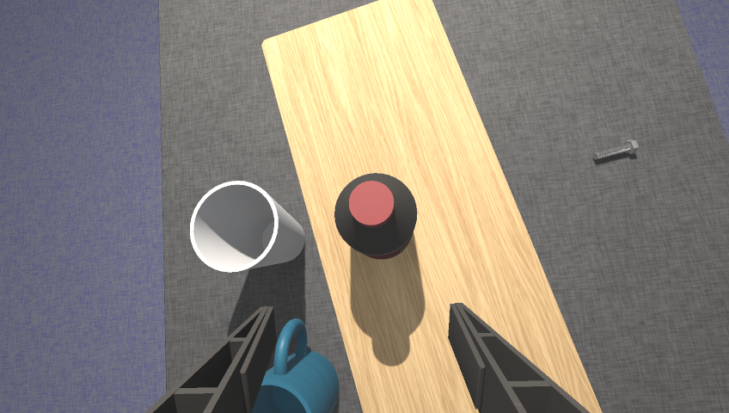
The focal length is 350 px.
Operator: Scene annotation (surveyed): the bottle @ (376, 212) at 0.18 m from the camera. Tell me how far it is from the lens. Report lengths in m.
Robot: The stated value is 0.18 m.
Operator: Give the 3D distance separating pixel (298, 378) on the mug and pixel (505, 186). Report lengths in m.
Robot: Straight line: 0.207 m.
